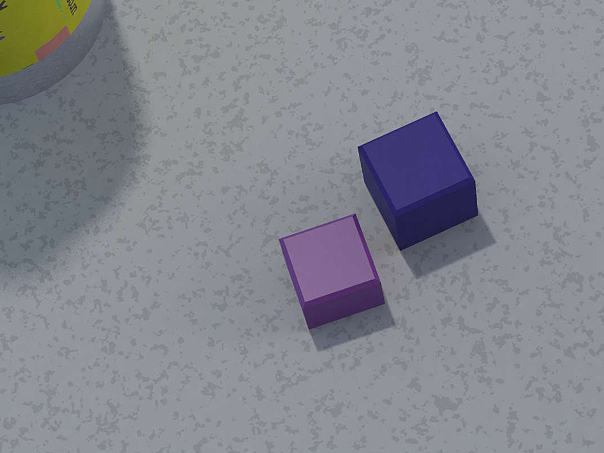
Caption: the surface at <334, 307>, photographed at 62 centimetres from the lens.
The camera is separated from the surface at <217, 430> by 62 centimetres.
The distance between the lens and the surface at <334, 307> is 62 centimetres.
